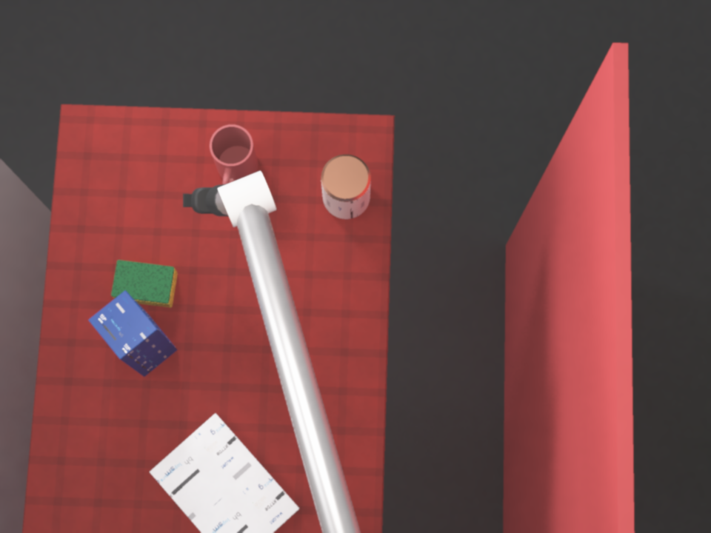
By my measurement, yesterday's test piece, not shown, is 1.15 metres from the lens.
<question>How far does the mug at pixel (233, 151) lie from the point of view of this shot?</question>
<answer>approximately 1.93 metres</answer>
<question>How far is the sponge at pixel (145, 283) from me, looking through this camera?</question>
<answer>approximately 1.85 metres</answer>
